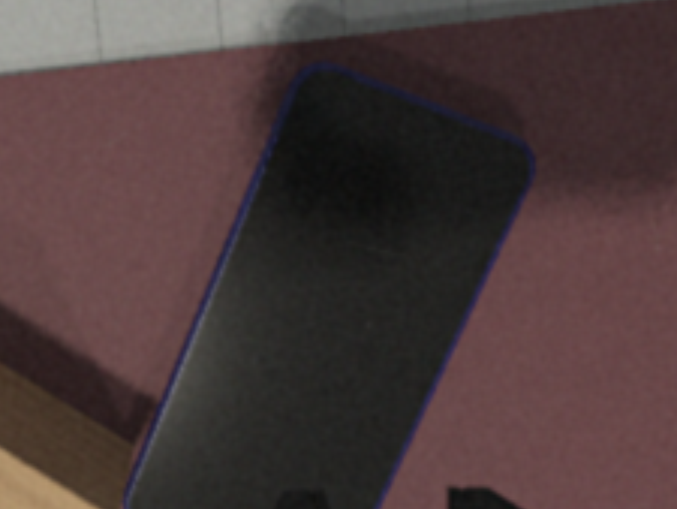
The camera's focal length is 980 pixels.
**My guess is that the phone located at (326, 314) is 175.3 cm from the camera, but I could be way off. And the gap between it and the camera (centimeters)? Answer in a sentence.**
The camera sees the phone located at (326, 314) at a depth of 26.6 cm.

